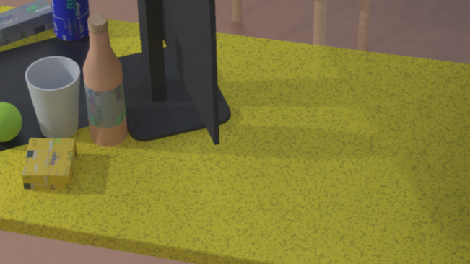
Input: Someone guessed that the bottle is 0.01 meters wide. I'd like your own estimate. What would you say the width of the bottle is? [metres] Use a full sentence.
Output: Measured across, the bottle comes to 0.06 meters.
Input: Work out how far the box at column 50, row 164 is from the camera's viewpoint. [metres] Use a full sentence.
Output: Relative to the camera, the box at column 50, row 164 sits at a depth of 2.07 meters.
